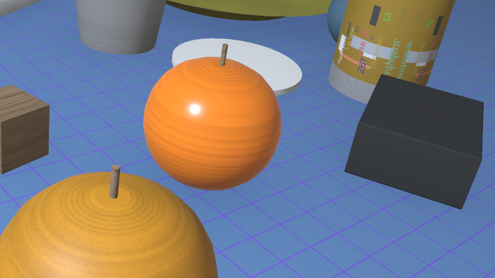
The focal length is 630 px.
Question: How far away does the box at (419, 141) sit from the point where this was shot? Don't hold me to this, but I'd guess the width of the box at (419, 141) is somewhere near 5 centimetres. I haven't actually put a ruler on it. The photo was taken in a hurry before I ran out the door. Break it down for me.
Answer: Actual size ≈ 6.3 cm
Edges: (360, 119), (481, 158)
Size in pixels = √((481 − 360)² + (158 − 119)²) = 127 px
Distance = focal length × actual size / size in pixels = 630 × 6.3 / 127 = 31.3 cm
